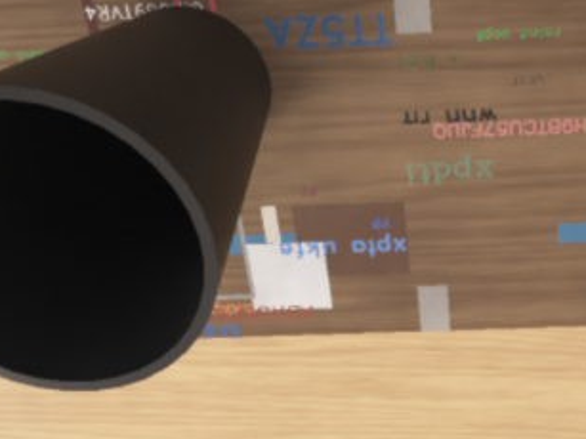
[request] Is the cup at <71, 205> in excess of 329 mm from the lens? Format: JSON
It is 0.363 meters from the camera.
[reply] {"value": true}
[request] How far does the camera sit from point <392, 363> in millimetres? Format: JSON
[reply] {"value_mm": 467}
